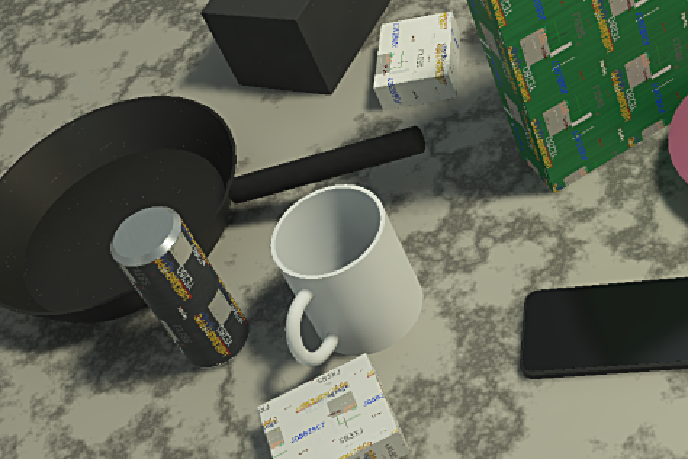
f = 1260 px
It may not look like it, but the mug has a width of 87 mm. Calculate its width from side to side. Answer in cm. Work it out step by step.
Actual size ≈ 8.7 cm (given)
No estimate is needed, so the answer is 8.7 cm.
